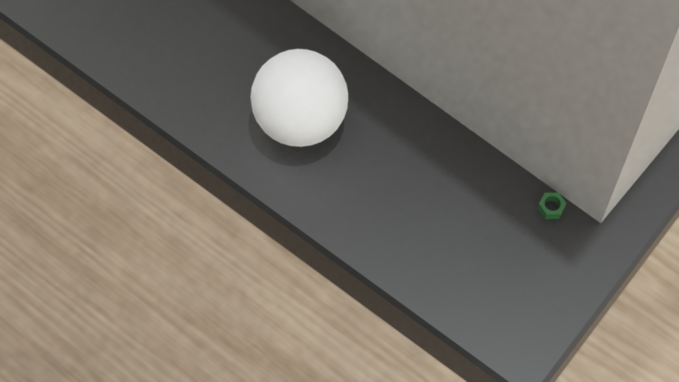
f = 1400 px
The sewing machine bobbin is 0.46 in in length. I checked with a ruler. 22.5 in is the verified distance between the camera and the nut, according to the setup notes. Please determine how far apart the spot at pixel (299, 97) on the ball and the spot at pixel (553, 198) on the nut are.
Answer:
4.4 in.
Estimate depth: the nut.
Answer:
22.5 in.
